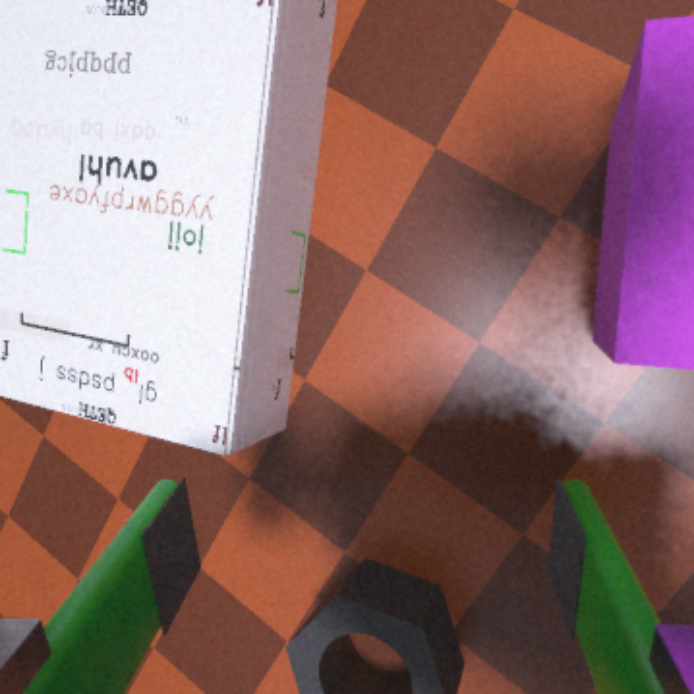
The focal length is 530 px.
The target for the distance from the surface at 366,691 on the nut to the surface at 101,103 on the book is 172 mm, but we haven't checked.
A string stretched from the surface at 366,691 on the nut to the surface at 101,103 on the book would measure 166 mm.
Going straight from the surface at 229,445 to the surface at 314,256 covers 56 mm.
